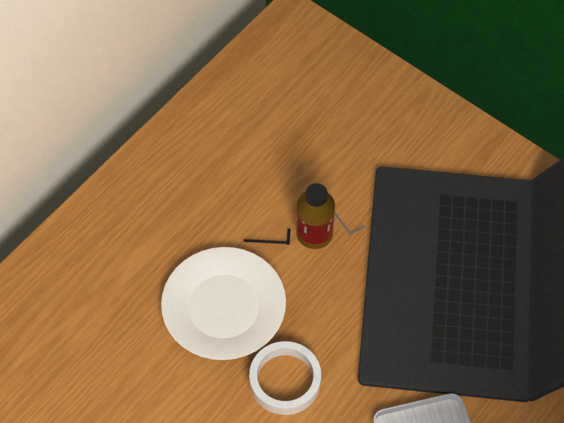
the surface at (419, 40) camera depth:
10.2 feet.
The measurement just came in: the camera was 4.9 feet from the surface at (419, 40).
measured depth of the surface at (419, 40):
4.9 feet.
